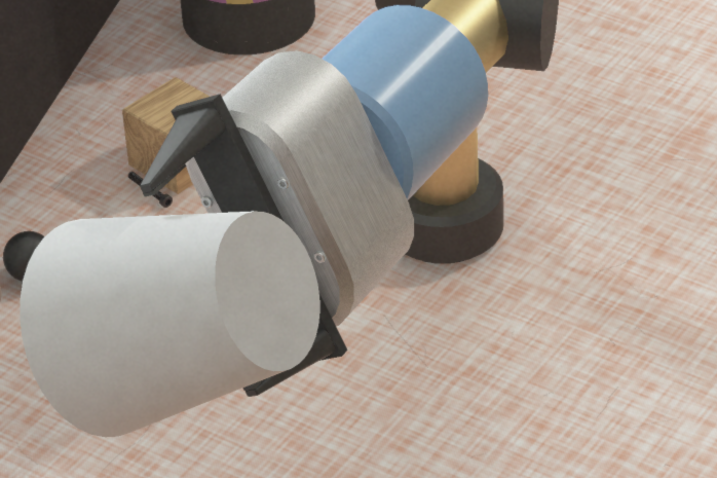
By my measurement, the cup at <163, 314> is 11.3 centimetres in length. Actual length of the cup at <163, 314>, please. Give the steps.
Physical size = 11.3 cm (from the question)
Answer: 11.3 cm
